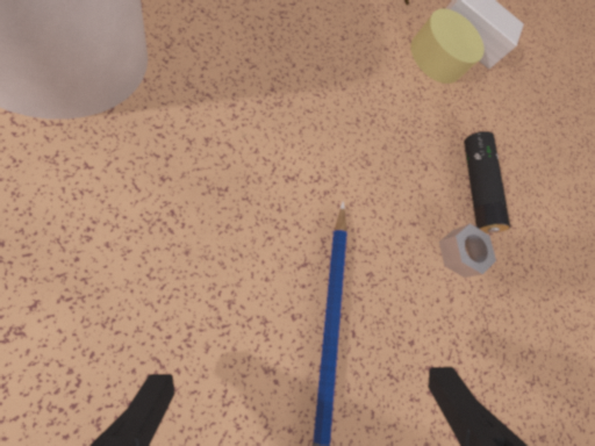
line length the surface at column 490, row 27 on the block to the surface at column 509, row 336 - 21.9 centimeters.
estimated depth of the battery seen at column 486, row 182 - 19.9 centimeters.
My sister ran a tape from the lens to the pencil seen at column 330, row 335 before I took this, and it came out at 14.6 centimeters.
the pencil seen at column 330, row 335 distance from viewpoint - 14.6 centimeters.
